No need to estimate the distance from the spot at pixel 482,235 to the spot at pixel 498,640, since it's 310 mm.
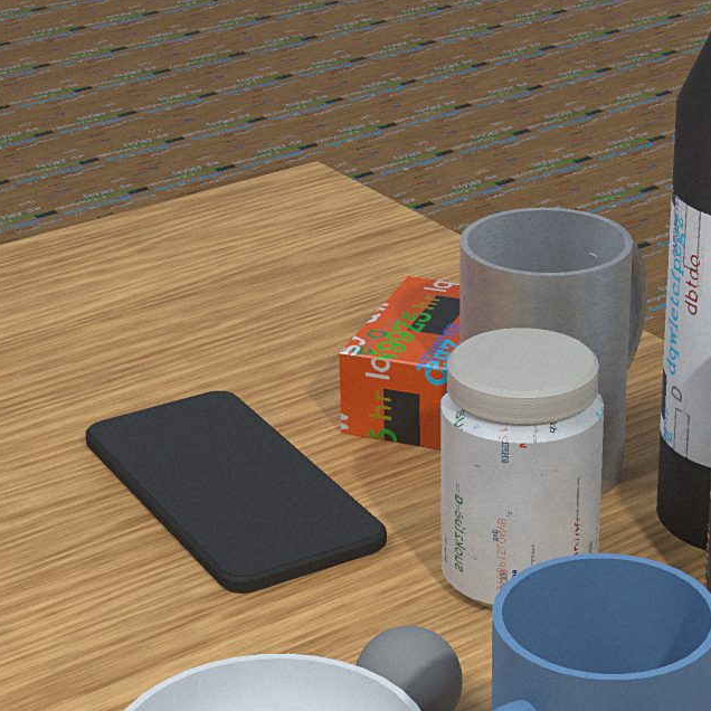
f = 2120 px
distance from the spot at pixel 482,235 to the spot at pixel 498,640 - 310 mm
